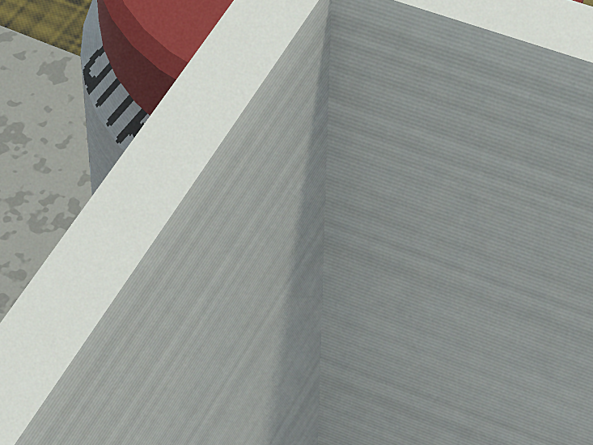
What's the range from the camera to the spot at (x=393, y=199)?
The depth is 24.2 centimetres.

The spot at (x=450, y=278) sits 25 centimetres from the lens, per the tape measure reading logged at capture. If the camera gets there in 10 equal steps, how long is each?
It works out to 2.5 centimetres.

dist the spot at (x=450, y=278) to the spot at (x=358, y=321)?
I get 1.7 centimetres.

